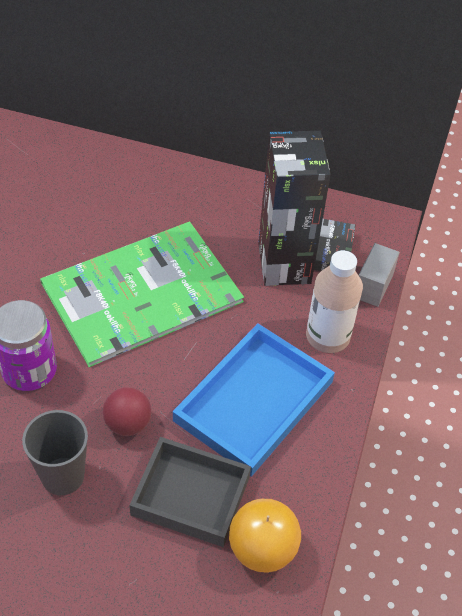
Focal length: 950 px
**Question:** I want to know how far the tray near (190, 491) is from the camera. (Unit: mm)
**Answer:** about 1079 mm

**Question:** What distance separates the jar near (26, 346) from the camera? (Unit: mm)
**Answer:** about 1082 mm

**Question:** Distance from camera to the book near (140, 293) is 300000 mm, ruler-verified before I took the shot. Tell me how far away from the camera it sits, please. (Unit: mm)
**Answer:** That 300000 mm doesn't fit this picture. I'd estimate 1241 mm.

